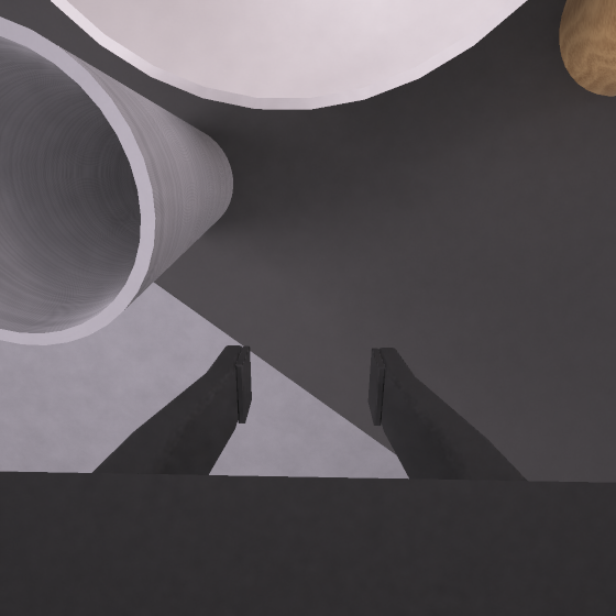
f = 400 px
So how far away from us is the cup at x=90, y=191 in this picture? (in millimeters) I'd estimate 150 millimetres.
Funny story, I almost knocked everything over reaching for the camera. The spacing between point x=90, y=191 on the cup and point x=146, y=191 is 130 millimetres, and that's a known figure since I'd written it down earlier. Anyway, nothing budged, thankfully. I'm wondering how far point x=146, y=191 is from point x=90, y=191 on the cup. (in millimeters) It's 130 millimetres, as stated.
